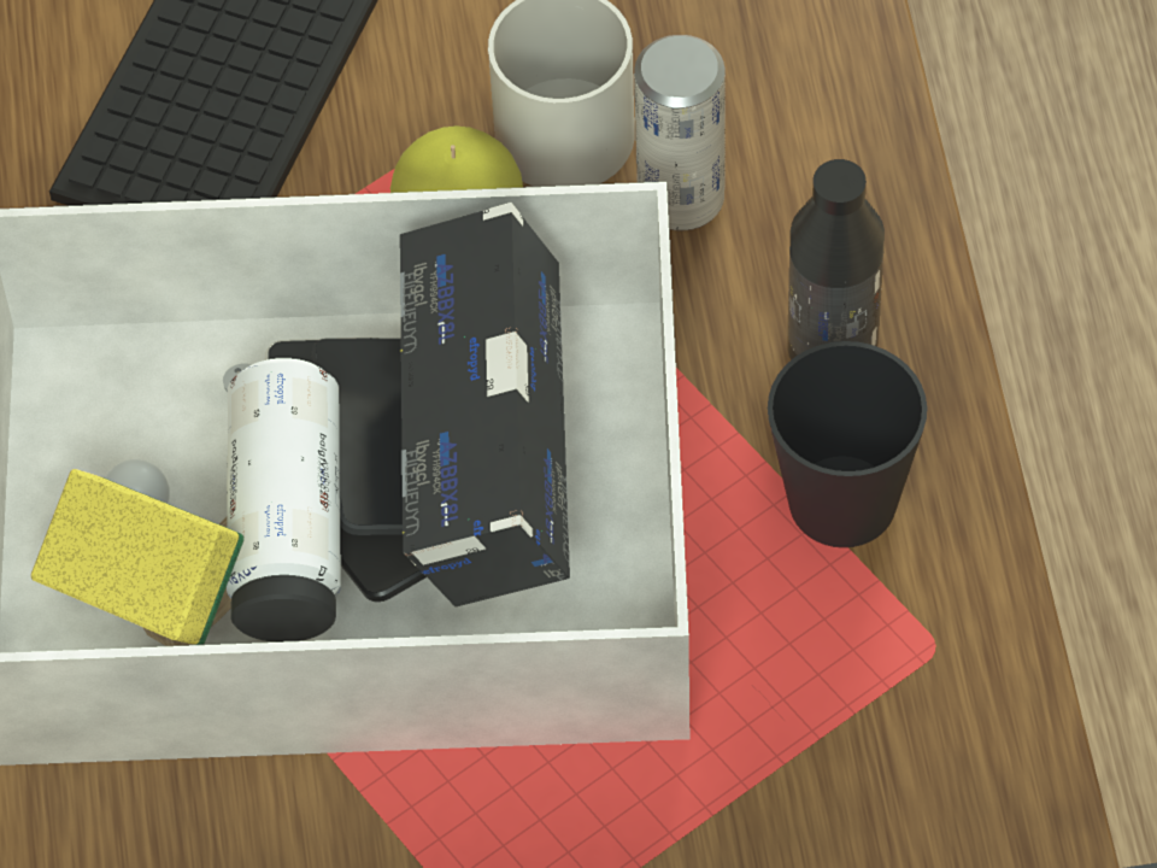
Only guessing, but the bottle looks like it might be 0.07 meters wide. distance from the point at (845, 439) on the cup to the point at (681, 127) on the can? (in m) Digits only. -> 0.21
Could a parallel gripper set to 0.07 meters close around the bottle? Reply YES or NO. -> YES
